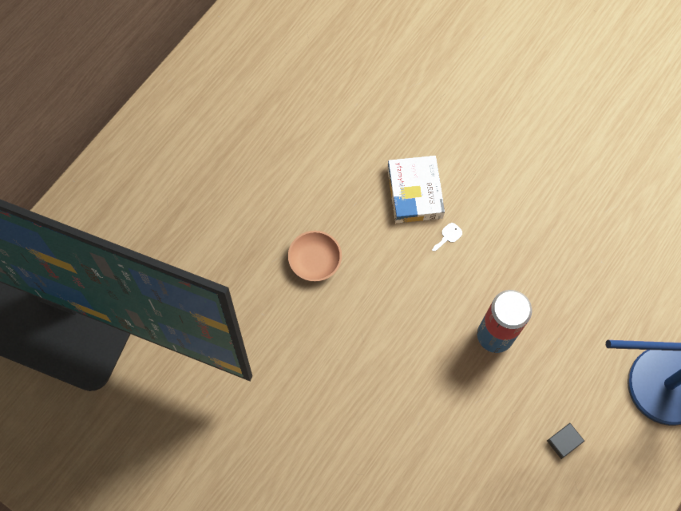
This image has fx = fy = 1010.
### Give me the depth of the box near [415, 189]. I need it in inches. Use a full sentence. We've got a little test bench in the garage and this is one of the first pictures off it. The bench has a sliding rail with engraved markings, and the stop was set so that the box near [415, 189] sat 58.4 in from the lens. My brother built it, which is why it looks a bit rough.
Relative to the camera, the box near [415, 189] sits at a depth of 58.4 in.

